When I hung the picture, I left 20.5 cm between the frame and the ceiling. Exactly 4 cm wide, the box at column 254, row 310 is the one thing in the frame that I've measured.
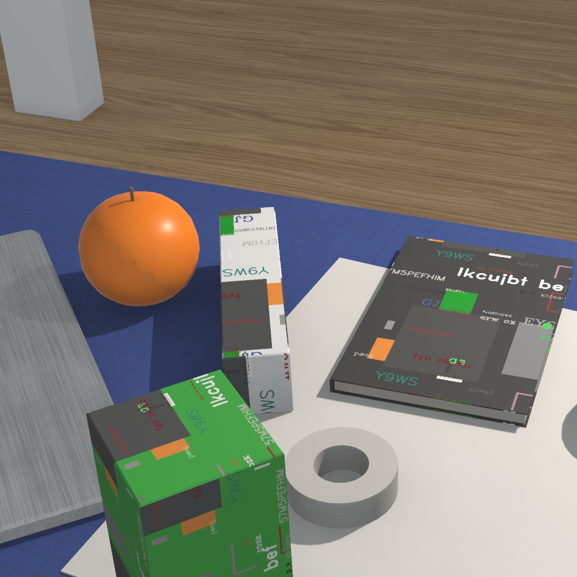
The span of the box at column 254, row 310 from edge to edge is 4 cm.
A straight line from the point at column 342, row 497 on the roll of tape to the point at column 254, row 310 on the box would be 15.7 cm long.
